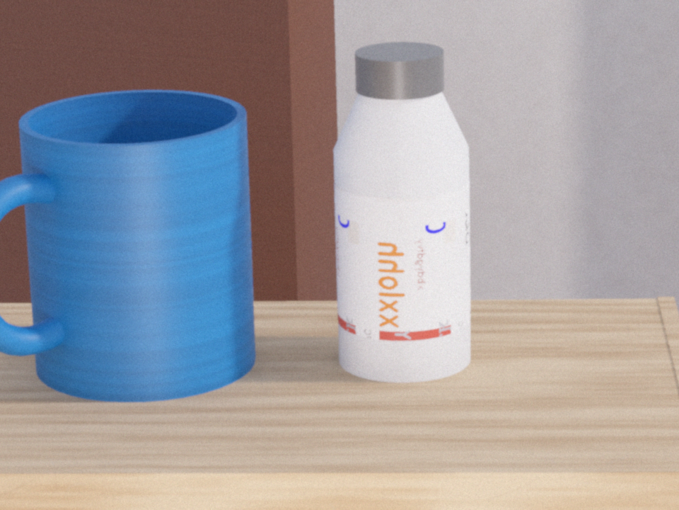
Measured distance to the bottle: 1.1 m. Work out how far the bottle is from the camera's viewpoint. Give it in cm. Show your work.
Depth = 110.0 cm (your figure)
There's nothing to calculate: the depth is 110.0 cm.
